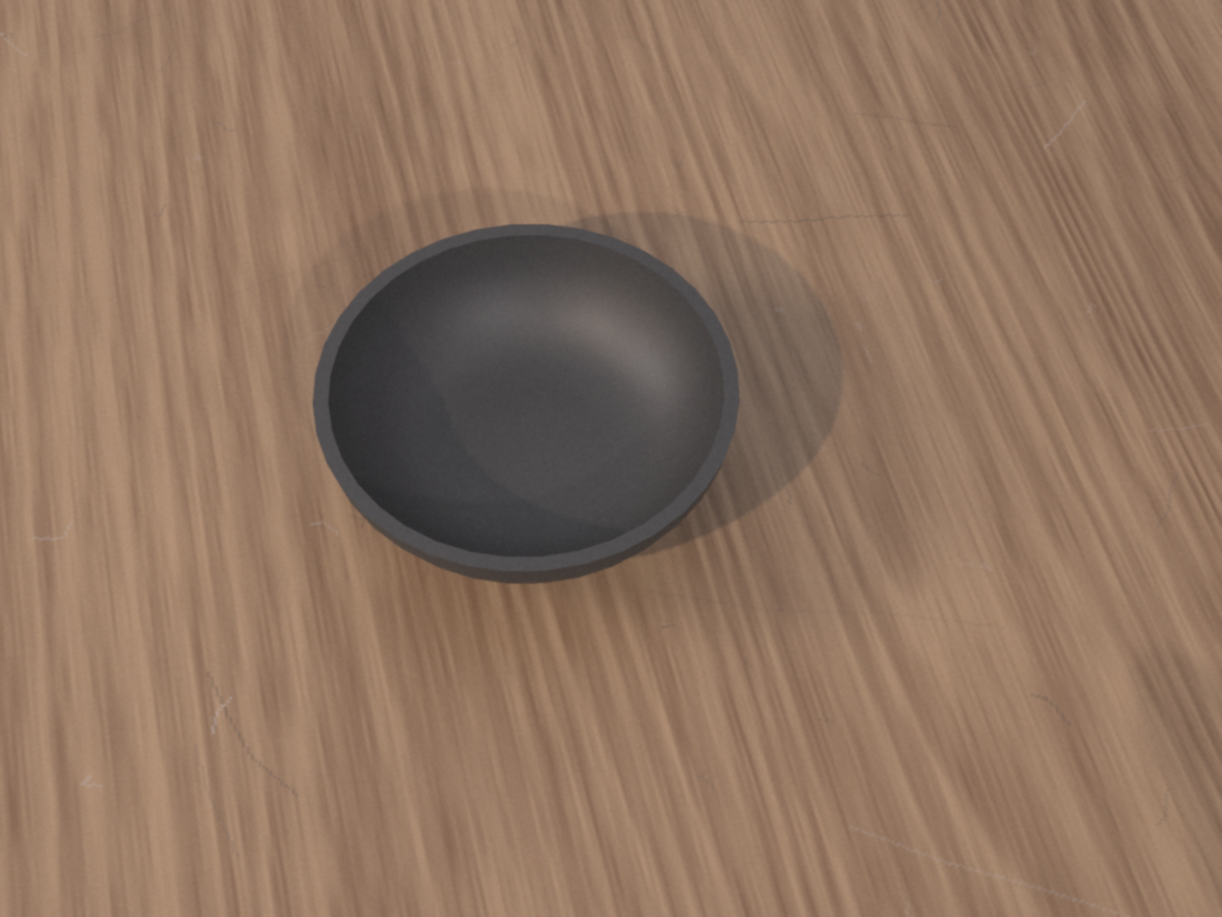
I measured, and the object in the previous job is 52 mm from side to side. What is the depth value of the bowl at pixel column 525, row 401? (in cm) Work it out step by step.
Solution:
Real size ≈ 8.2 cm
Endpoints: (313, 403), (738, 403)
Apparent size = 738 − 313 = 425 px
Focal length ≈ 1890 px
Depth = focal length × real size / apparent size = 1890 × 8.2 / 425 = 36.5 cm
